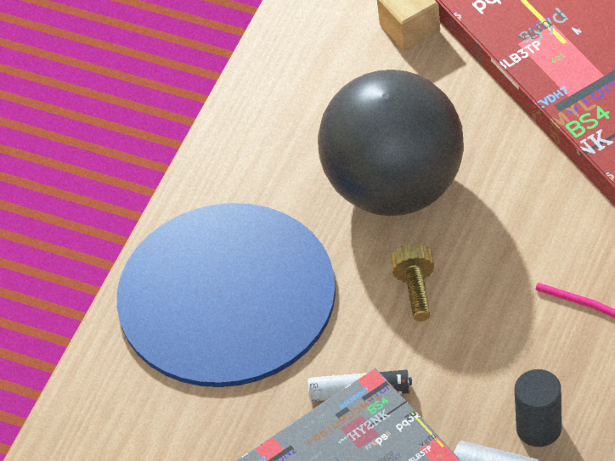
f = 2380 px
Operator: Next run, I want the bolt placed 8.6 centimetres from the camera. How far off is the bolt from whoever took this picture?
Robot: Its depth is about 107.1 centimetres.
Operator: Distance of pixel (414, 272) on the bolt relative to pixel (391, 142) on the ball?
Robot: About 6.1 centimetres.
